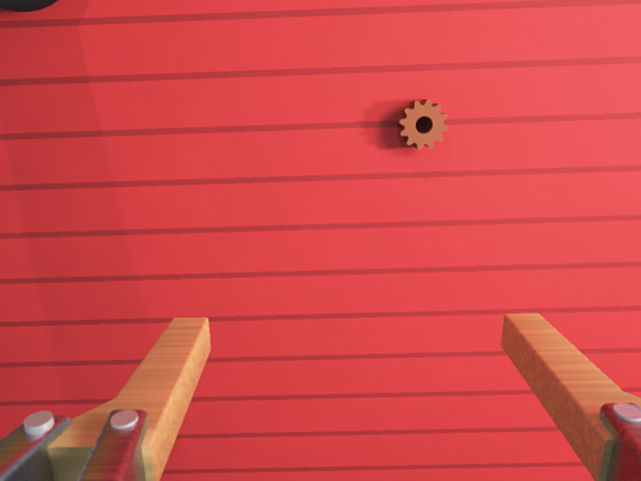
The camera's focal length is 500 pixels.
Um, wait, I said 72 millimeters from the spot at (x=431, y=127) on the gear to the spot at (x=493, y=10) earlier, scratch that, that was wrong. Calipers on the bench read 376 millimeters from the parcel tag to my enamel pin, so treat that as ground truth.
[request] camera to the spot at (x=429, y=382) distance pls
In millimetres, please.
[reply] 404 millimeters.
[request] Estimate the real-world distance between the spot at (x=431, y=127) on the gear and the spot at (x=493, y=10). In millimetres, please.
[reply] 84 millimeters.
